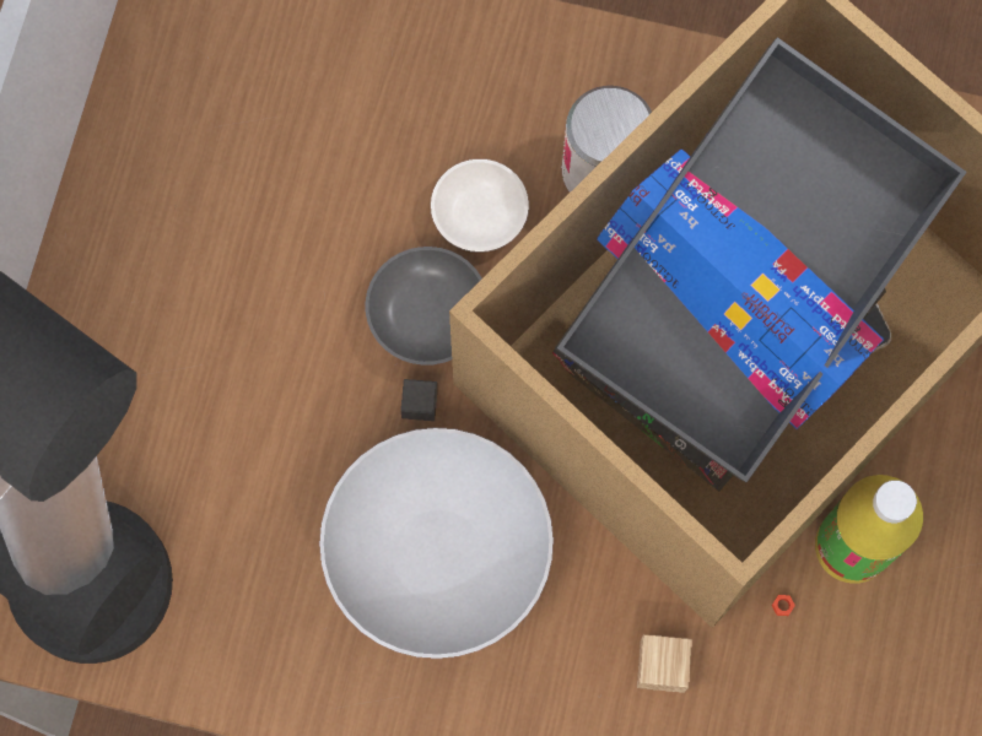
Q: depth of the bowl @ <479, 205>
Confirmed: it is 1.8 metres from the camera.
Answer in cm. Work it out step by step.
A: Distance = 180.0 cm (from the question)
There's nothing to calculate: the depth is 180.0 cm.
